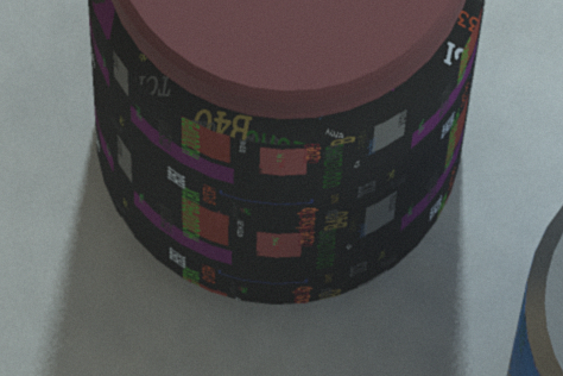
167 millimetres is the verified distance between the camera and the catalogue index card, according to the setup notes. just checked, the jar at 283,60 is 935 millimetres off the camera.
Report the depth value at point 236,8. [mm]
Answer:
938
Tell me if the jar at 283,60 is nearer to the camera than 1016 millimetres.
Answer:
yes
